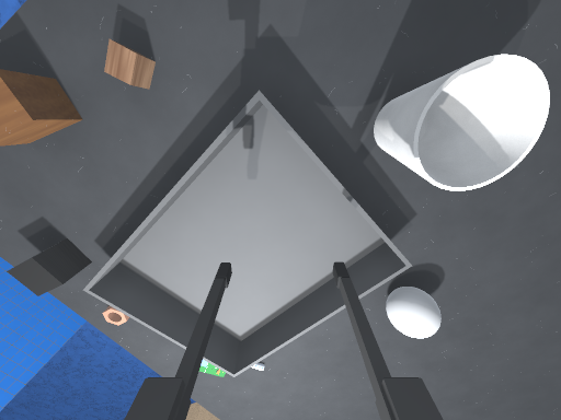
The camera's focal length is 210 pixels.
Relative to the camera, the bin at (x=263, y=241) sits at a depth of 29.2 cm.
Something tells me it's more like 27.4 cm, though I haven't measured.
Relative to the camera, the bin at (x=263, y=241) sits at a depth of 29.2 cm.
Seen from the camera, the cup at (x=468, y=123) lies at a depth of 18.8 cm.
